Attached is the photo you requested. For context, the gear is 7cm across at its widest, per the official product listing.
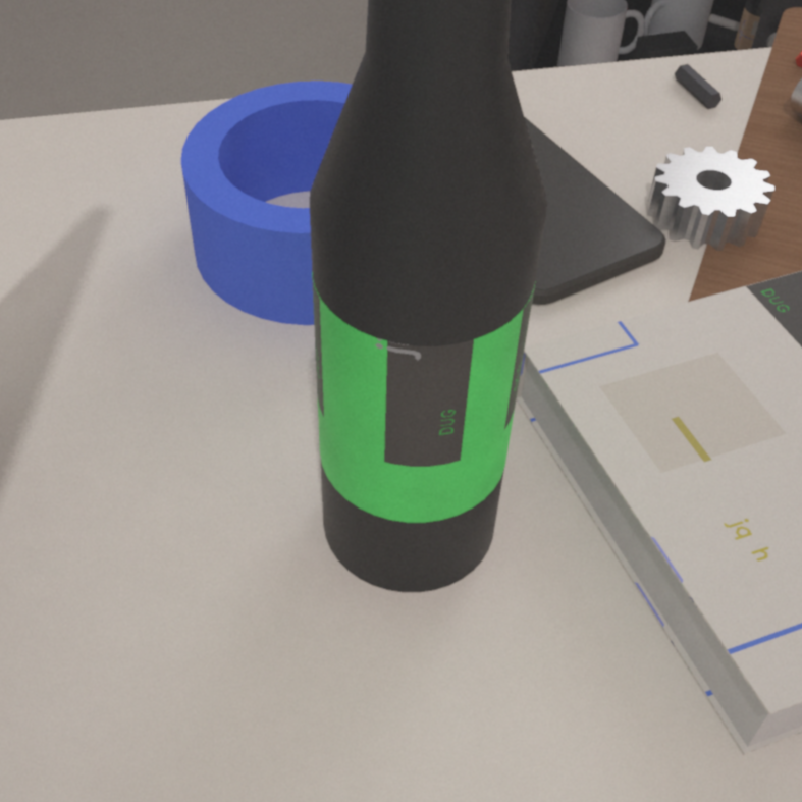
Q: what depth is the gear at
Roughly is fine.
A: 64cm from the camera.
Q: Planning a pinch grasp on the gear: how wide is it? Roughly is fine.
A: 7cm
